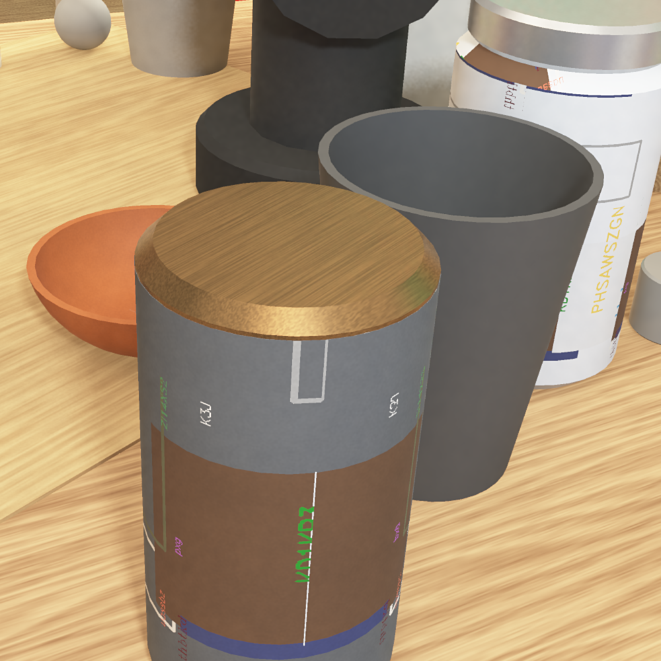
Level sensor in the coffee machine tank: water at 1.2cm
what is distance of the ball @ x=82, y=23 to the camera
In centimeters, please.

Its depth is about 68.1cm.

